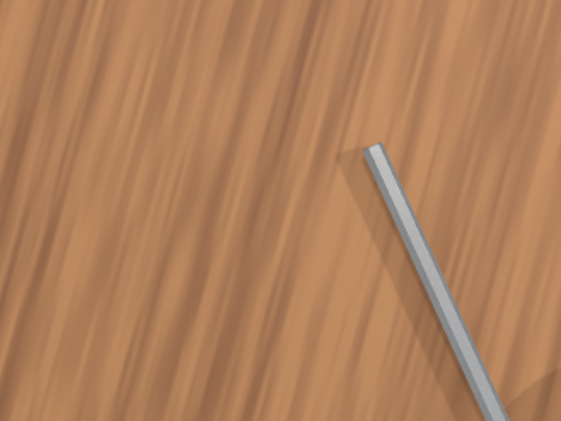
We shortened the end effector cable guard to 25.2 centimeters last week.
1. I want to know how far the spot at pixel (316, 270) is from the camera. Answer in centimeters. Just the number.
21.5
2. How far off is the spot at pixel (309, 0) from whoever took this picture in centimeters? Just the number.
21.6
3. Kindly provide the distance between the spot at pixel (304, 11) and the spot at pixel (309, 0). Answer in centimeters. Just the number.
0.3
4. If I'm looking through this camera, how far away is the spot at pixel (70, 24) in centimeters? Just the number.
21.4
